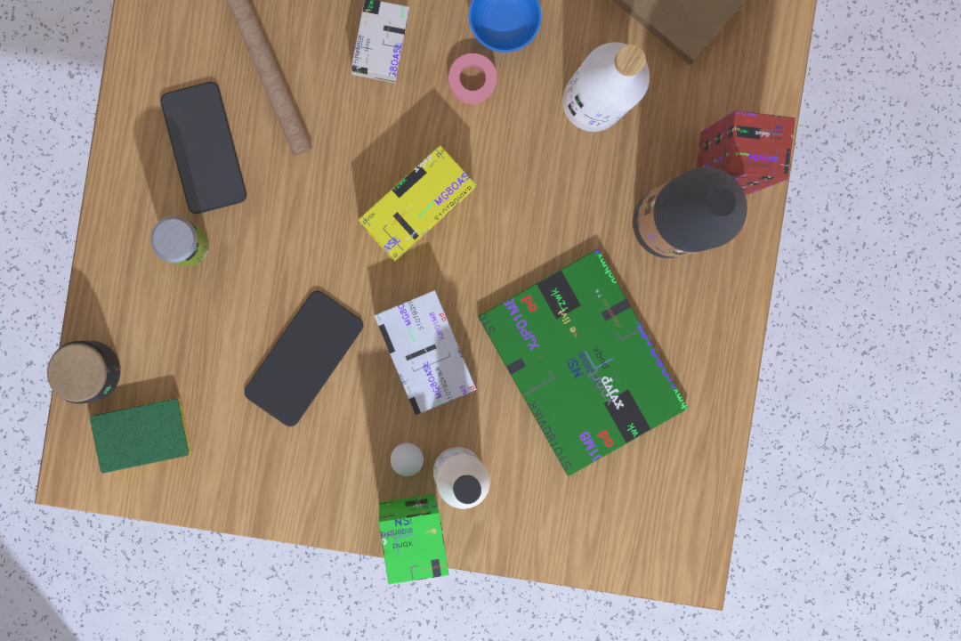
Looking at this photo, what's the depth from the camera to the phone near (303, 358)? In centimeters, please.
197 centimetres

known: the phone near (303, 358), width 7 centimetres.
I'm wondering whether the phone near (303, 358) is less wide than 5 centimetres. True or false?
false

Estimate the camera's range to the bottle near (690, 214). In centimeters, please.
160 centimetres

